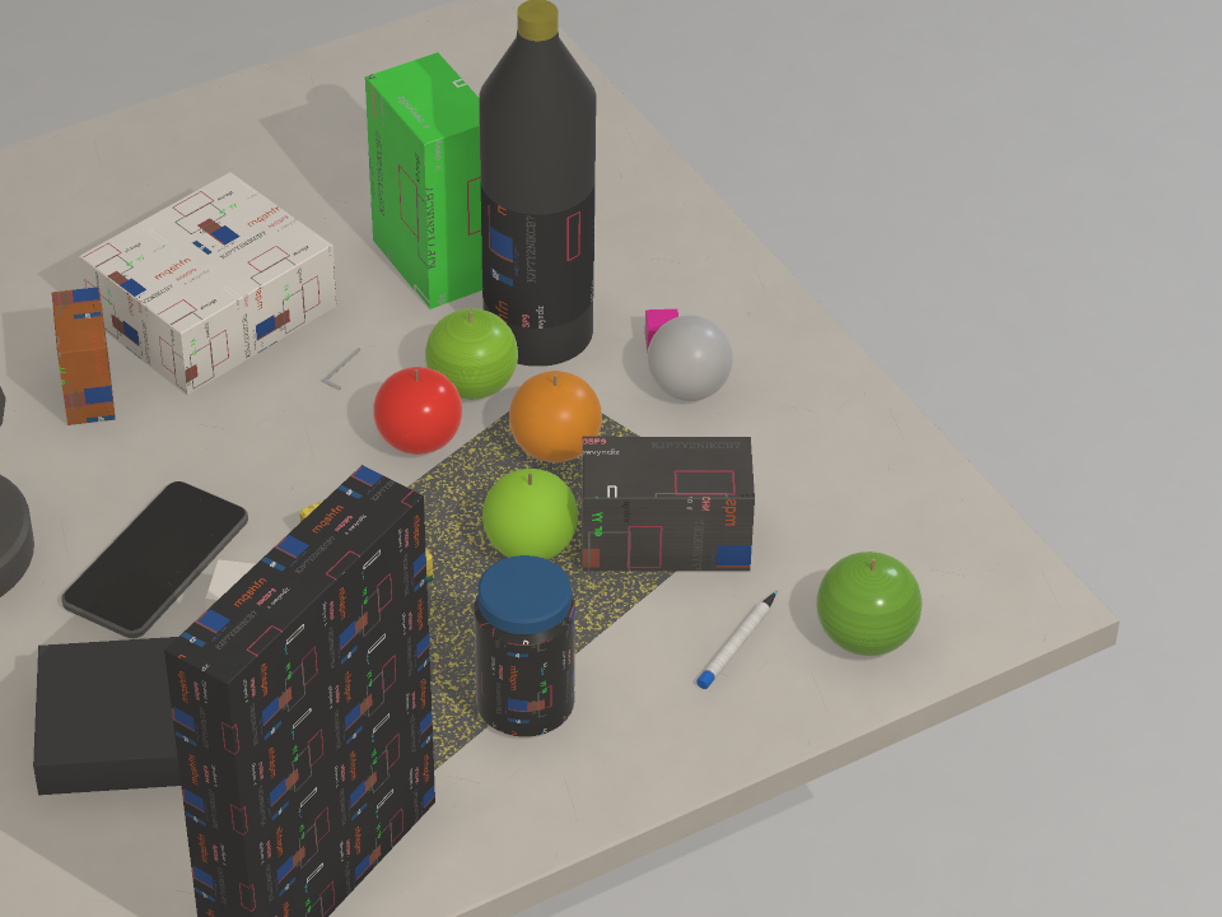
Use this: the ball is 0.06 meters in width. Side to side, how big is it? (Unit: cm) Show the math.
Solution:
Real size = 6.0 cm (as stated)
Answer: 6.0 cm
